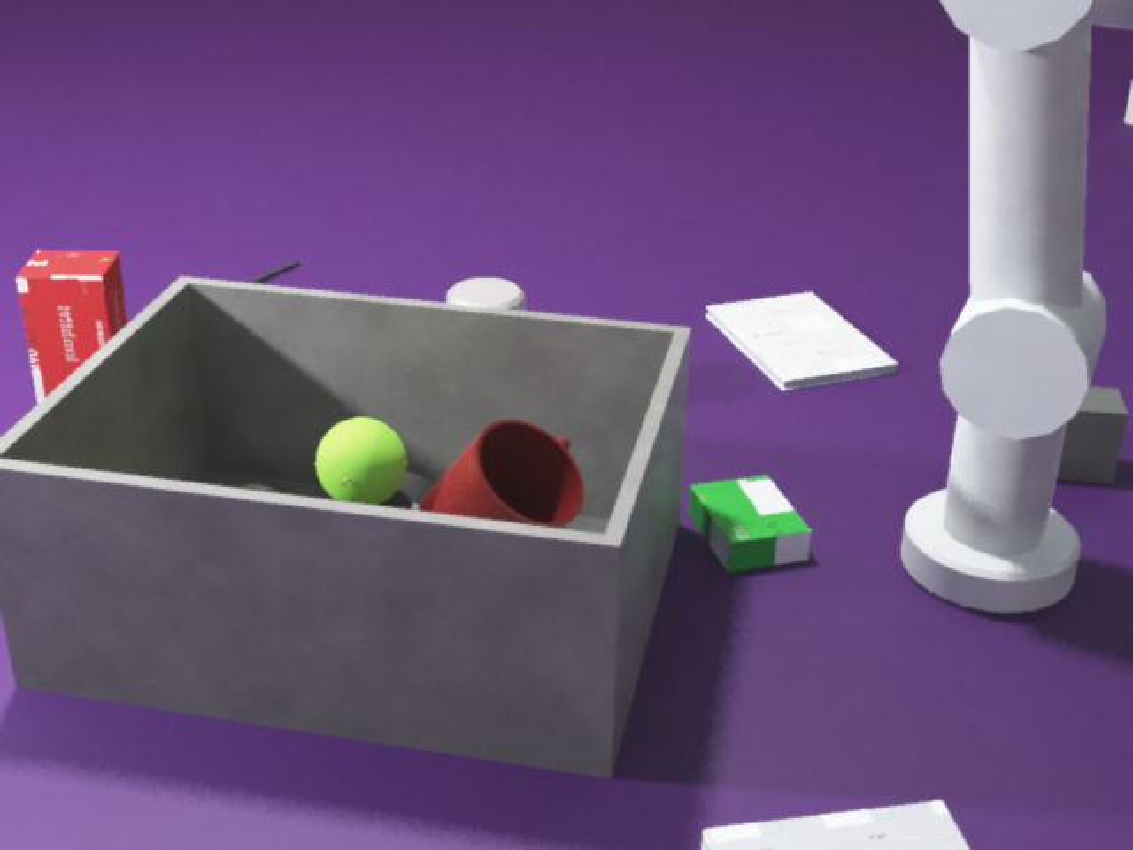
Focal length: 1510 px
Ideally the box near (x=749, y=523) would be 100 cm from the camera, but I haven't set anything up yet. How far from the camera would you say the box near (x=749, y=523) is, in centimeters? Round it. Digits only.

114

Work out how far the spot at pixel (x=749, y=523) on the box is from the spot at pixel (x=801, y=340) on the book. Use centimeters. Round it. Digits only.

37

